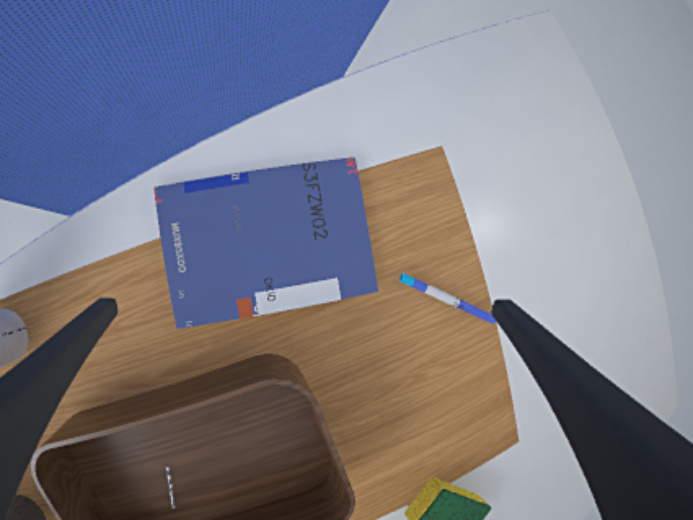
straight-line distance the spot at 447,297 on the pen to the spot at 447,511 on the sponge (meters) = 0.24
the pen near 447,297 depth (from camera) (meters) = 0.39
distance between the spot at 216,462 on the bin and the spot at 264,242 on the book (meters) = 0.22
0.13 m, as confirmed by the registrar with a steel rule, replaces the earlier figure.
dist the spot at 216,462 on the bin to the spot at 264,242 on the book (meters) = 0.13
